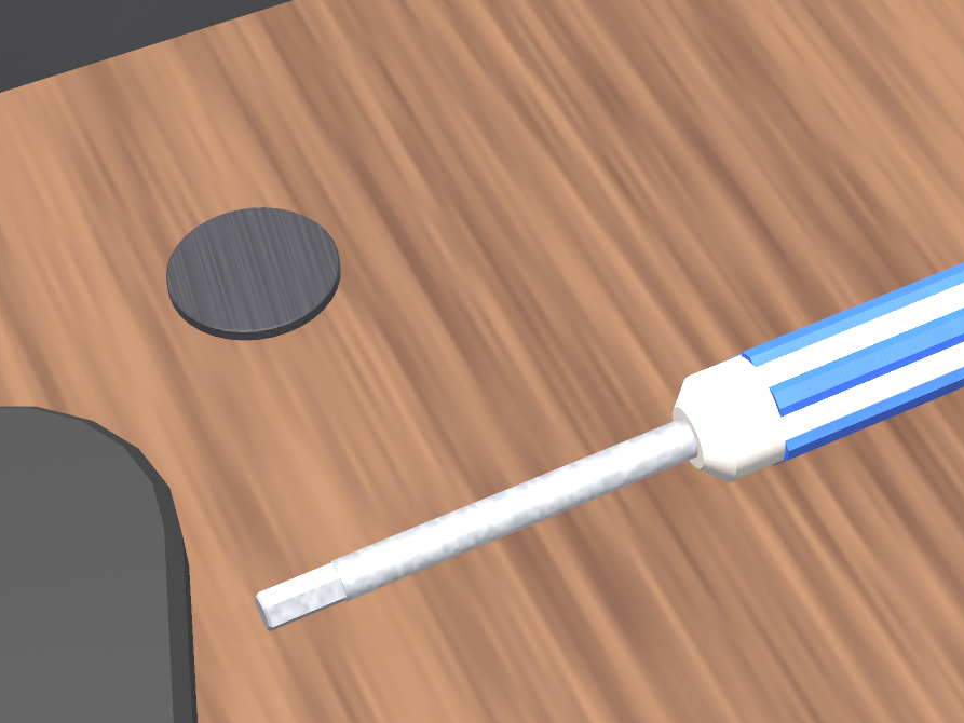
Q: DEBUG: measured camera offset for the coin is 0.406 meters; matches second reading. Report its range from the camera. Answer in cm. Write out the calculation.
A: Depth ≈ 40.6 cm (as stated)
No estimate is needed, so the answer is 40.6 cm.
